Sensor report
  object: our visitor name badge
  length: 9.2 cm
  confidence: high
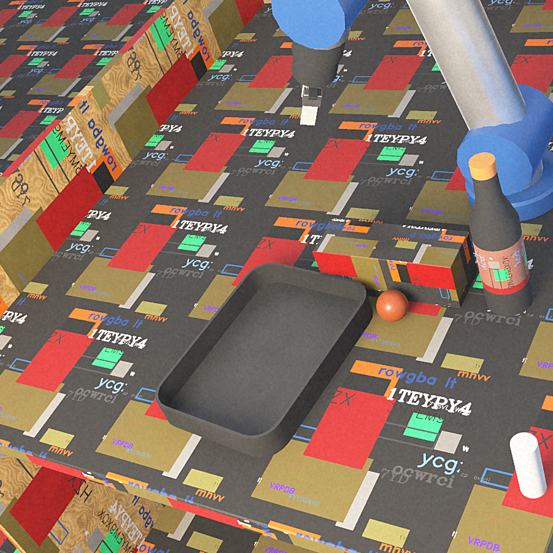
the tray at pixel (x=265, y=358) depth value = 130.5 cm
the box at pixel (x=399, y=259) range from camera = 125.6 cm
